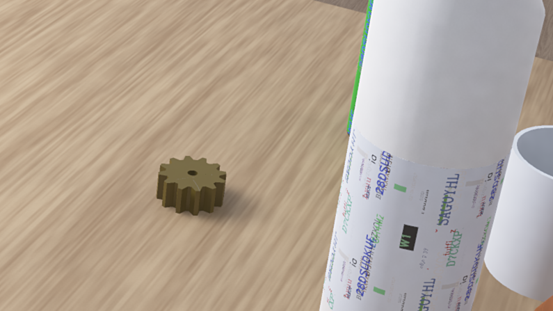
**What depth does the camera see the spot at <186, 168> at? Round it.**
0.85 m.

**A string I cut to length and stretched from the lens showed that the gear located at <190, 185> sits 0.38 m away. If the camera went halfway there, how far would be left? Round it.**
0.19 m.

